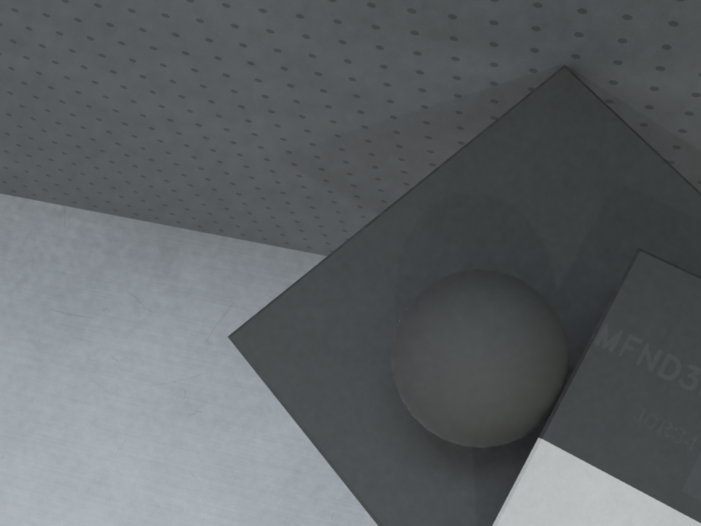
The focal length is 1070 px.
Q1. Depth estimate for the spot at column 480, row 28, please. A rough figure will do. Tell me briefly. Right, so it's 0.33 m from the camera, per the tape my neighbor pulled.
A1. I'll go with the given 0.33 m.

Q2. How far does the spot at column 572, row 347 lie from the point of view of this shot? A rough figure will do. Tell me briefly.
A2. That's 0.31 m.

